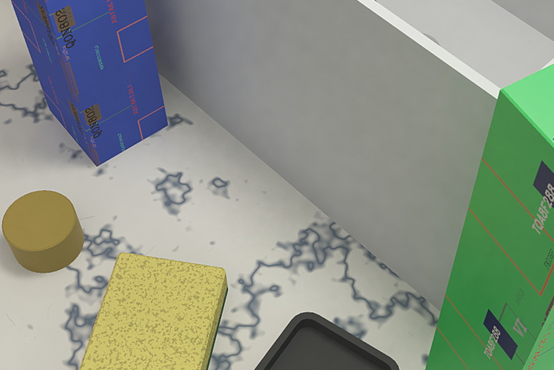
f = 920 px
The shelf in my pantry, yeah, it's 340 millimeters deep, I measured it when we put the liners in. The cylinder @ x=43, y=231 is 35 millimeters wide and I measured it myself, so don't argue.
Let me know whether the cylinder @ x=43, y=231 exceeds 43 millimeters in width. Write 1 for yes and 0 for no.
0
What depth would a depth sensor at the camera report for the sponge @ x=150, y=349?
422 millimeters
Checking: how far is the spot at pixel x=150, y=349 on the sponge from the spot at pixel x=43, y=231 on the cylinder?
85 millimeters
